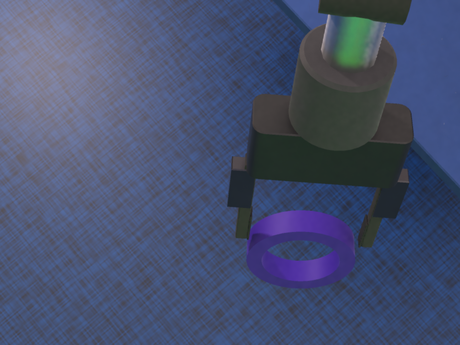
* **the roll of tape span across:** 10.2 centimetres
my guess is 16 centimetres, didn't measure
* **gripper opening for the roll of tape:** 10.2 centimetres
